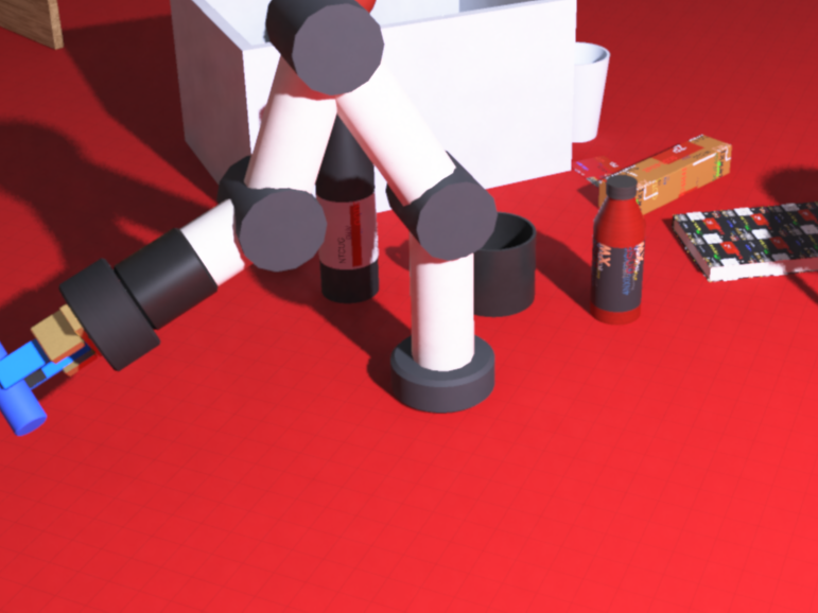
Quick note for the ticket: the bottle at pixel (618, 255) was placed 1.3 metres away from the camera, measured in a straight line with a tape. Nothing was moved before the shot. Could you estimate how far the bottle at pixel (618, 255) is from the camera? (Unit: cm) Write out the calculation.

Distance ≈ 130.0 cm (your figure)
There's nothing to calculate: the depth is 130.0 cm.
